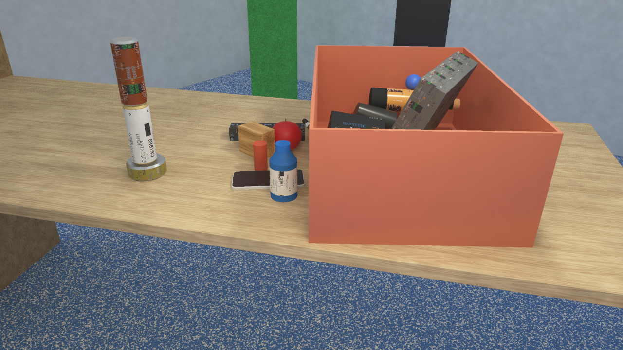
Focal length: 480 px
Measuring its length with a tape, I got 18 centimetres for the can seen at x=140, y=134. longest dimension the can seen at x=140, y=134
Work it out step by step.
Actual span ≈ 18.0 cm (from the question)
So the length is 18.0 cm.
